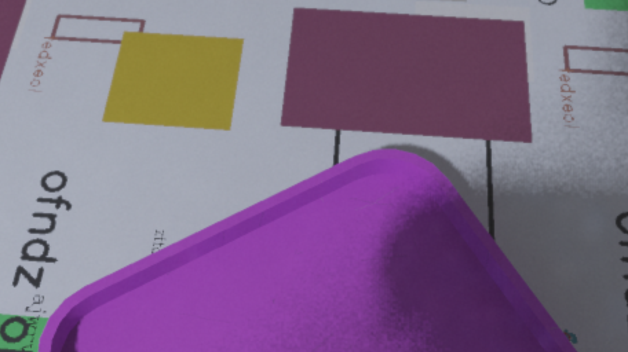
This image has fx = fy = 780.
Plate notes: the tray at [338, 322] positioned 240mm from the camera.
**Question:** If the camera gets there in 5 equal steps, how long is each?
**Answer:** 48mm

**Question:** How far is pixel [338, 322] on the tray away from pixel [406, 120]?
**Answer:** 81mm

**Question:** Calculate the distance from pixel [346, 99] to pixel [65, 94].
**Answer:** 103mm

